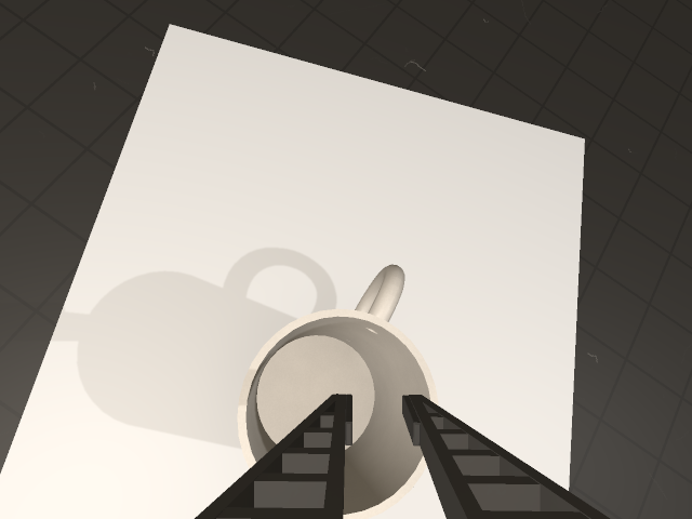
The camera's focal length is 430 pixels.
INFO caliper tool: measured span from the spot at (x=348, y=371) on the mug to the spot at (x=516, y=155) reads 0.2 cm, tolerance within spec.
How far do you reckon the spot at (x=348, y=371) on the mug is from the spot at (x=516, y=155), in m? It looks closer to 0.204 metres, so I'd double-check that 0.2 cm.
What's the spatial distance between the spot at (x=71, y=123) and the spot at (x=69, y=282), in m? approx. 0.105 metres
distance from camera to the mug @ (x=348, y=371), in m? approx. 0.263 metres
